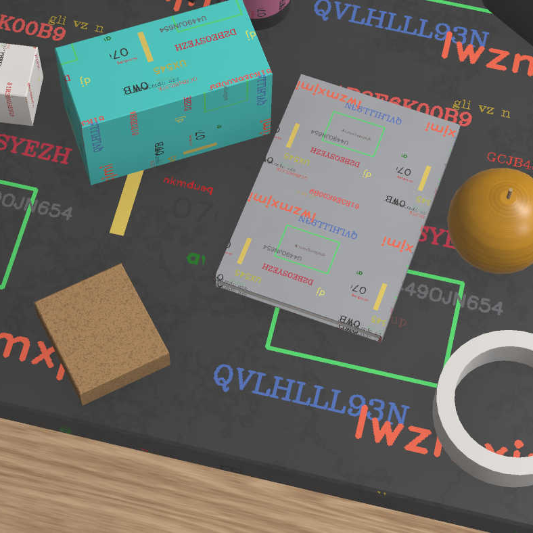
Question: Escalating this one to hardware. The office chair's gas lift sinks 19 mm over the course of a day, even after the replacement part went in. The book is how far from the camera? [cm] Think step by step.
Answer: Actual size ≈ 11.9 cm
Endpoints: (258, 176), (420, 236)
Size in the image = √((420 − 258)² + (236 − 176)²) = 173 px
Focal length ≈ 1650 px
Depth = focal length × actual size ÷ size in the image = 1650 × 11.9 ÷ 173 = 113.5 cm
